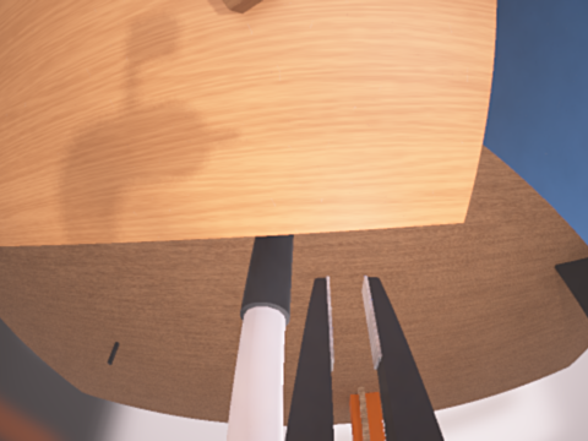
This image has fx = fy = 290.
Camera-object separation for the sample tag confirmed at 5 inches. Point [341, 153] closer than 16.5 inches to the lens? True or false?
True.
